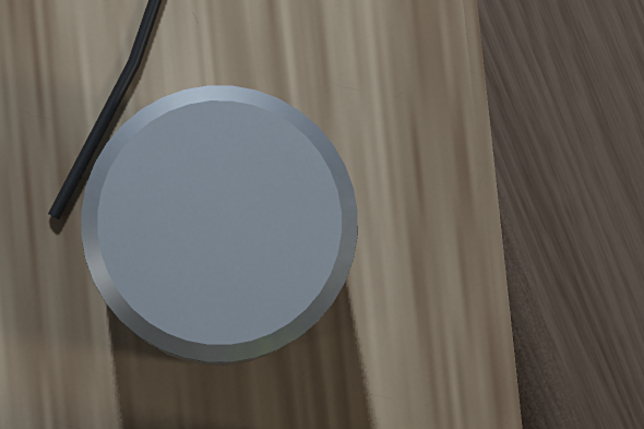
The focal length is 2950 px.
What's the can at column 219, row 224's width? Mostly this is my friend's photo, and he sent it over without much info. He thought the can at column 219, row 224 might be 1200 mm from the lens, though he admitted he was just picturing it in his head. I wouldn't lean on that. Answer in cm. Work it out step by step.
Depth ≈ 70.1 cm
Edge pixels: (121, 321), (316, 126)
Size in pixels = √((316 − 121)² + (321 − 126)²) = 276 px
Actual size = depth × size in pixels / focal length = 70.1 × 276 / 2950 = 6.6 cm
